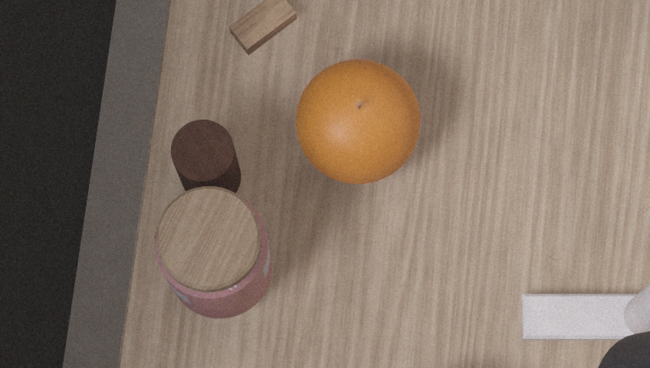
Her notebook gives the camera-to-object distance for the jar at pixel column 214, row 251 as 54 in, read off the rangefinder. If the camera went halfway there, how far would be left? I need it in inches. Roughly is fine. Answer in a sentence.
Going by the figure you gave, it's 27 in.
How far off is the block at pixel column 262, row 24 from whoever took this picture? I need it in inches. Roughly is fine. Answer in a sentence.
The camera is 61 in from the block at pixel column 262, row 24.
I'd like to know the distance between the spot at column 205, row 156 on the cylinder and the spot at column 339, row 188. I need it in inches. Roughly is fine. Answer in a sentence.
I get 6 in.
